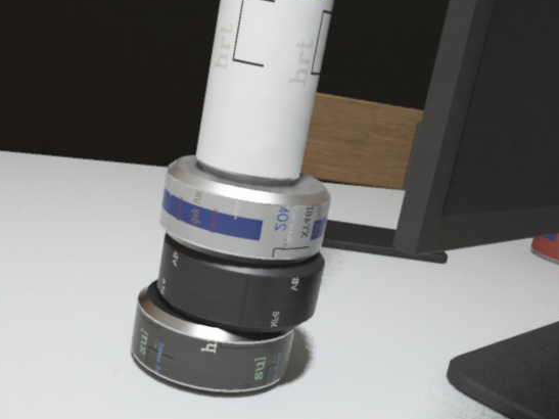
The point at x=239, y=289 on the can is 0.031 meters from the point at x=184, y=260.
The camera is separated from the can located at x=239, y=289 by 0.351 meters.
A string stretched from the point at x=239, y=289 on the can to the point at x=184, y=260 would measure 0.031 meters.
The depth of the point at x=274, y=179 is 0.355 meters.
